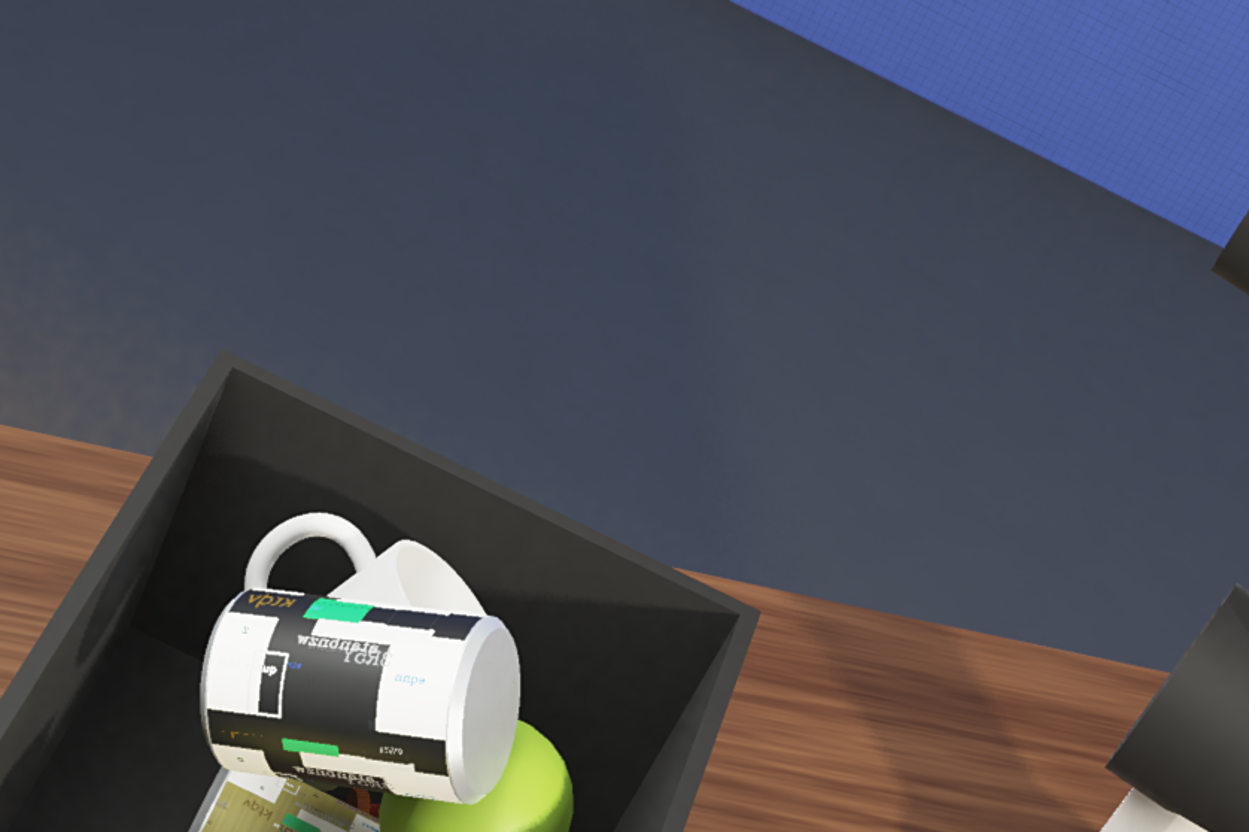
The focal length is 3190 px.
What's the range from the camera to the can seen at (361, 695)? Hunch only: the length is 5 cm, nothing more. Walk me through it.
True span ≈ 12.5 cm
Edges: (203, 671), (516, 715)
Apparent span = √((516 - 203)² + (715 - 671)²) = 316 px
Depth = focal length · true span / apparent span = 3190 · 12.5 / 316 = 126.2 cm
